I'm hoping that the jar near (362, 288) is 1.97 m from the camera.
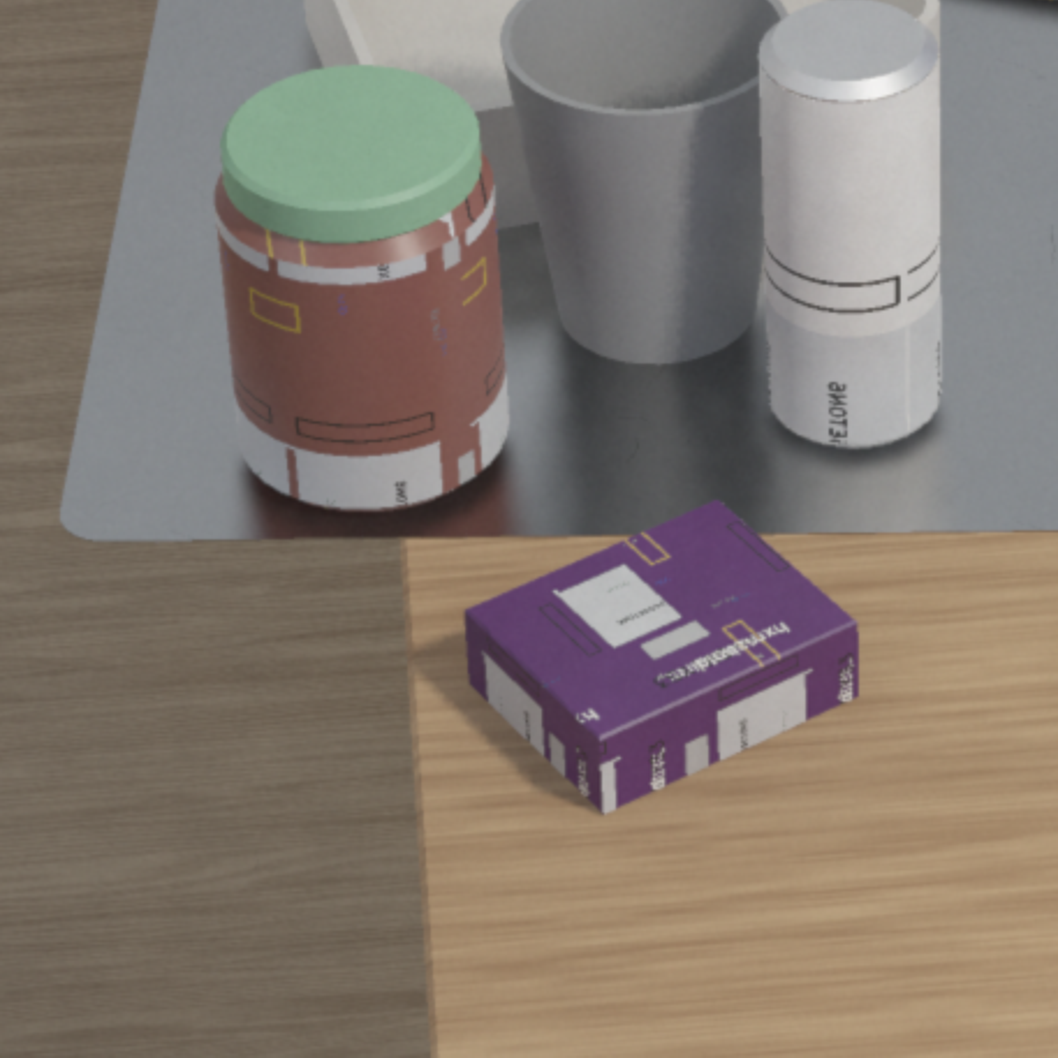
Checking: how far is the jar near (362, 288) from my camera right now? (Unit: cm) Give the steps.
True size ≈ 8.1 cm
Opposite edges: (226, 297), (498, 279)
Size in pixels = sqrt((498 - 226)^2 + (297 - 279)^2) = 273 px
Focal length ≈ 5420 px
Depth = focal length * true size / size in pixels = 5420 * 8.1 / 273 = 160.8 cm
